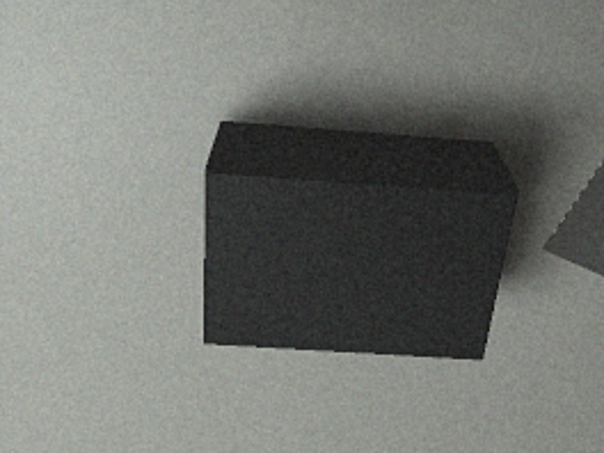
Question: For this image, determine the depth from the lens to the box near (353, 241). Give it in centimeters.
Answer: I'd say 16.6 centimetres.

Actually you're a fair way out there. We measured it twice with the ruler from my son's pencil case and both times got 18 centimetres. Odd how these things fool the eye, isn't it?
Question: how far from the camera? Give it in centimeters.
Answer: Using the given value, 18 centimetres.

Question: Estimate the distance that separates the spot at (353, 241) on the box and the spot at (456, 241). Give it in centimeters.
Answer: Straight line: 2.4 centimetres.

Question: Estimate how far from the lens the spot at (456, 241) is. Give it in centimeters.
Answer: 17.9 centimetres from the camera.

